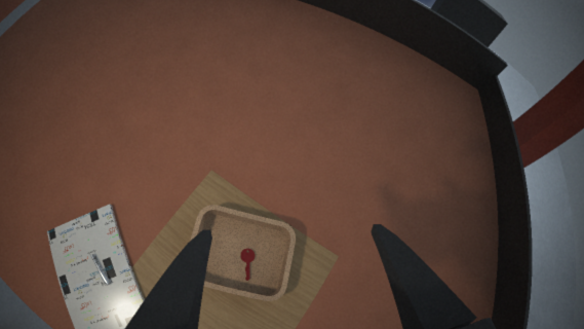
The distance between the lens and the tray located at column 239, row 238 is 408 mm.
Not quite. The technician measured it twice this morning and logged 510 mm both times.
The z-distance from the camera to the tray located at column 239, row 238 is 510 mm.
